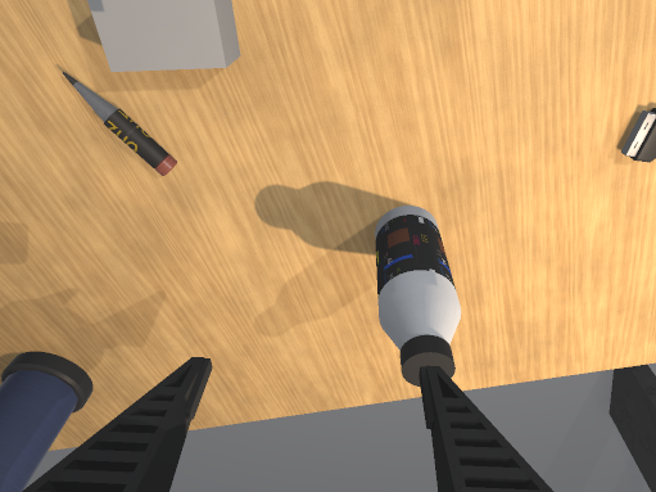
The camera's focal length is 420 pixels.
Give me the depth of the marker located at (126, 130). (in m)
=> 0.306 m
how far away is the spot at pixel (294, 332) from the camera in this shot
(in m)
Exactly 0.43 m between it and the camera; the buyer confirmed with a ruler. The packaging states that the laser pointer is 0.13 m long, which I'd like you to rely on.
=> 0.43 m
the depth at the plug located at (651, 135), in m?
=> 0.285 m
